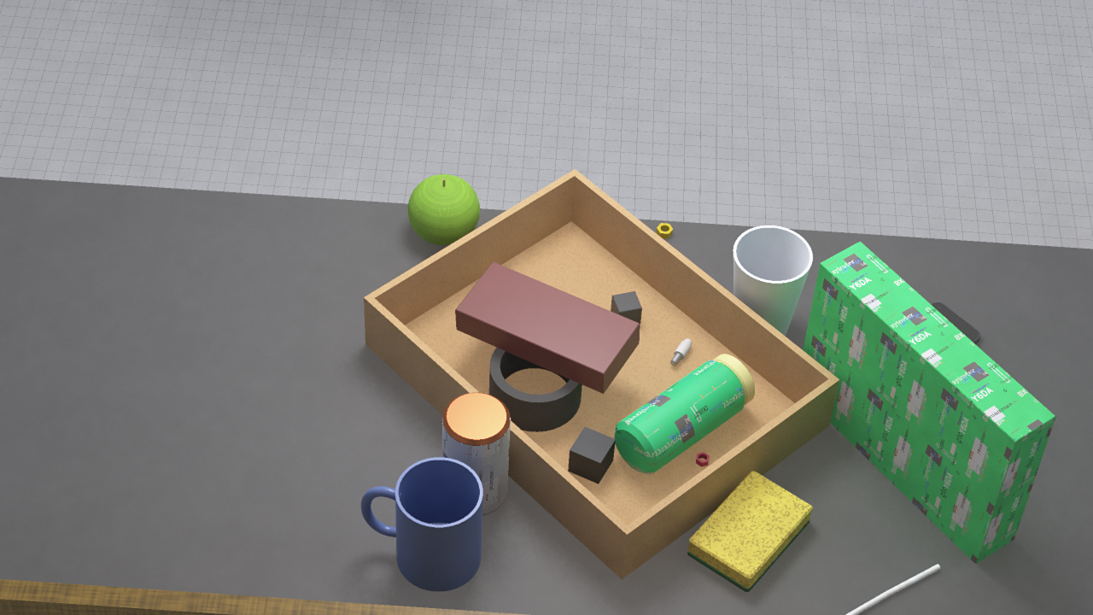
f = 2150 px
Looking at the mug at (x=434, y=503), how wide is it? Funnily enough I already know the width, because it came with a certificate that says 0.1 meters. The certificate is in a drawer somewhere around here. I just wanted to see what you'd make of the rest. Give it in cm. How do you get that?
Physical size = 10.0 cm (your figure)
There's nothing to calculate: the width is 10.0 cm.
